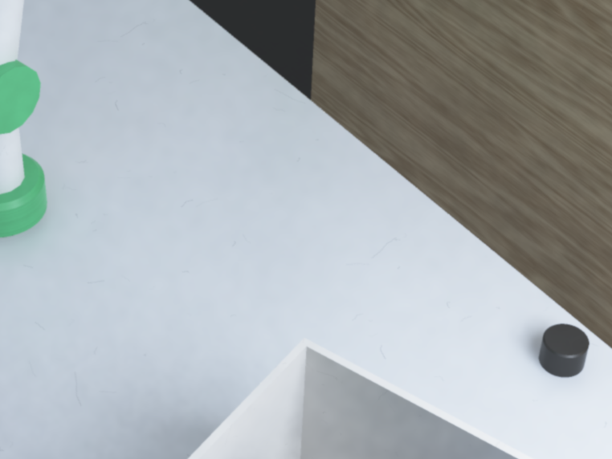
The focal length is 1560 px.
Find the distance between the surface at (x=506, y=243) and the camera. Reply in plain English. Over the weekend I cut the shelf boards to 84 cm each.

About 169 cm from the camera.

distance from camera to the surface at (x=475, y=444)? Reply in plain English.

Roughly 93 cm.

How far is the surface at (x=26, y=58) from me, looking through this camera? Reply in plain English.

The camera is 138 cm from the surface at (x=26, y=58).

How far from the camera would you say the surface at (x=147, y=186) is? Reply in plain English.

The depth is 126 cm.

